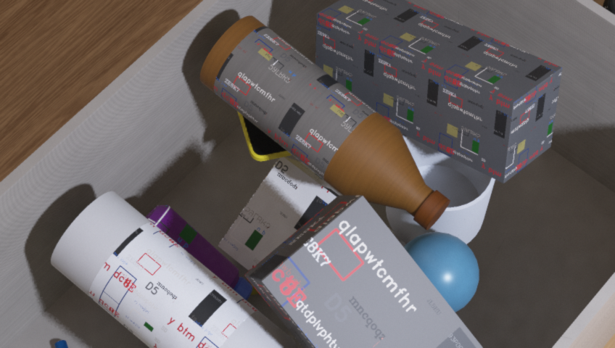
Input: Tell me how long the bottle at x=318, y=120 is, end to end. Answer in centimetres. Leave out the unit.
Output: 22.4
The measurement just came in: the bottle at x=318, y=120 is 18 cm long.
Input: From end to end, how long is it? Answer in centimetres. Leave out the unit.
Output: 18
